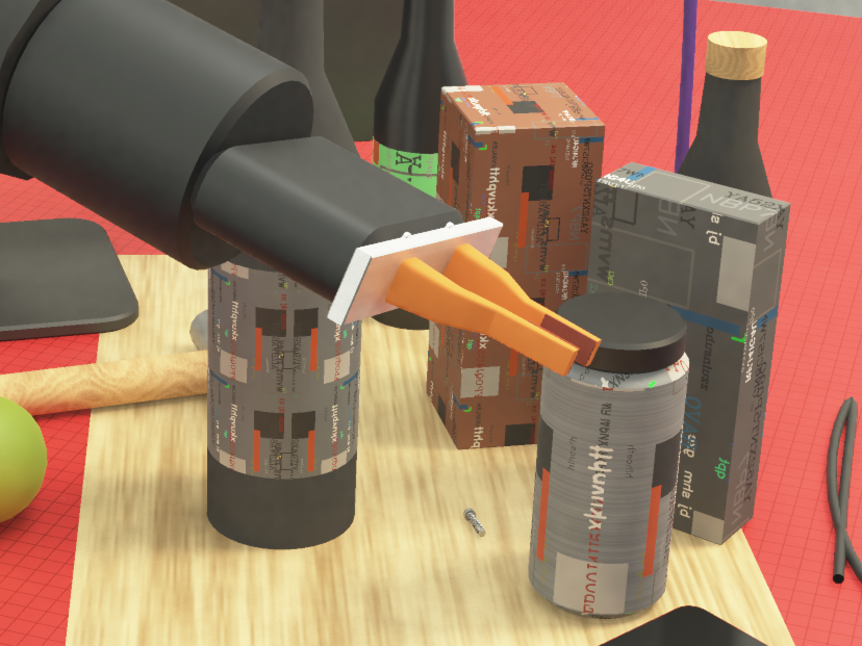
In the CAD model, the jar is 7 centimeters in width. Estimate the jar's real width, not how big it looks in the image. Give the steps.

Real span ≈ 7.0 cm (given)
Answer: 7.0 cm
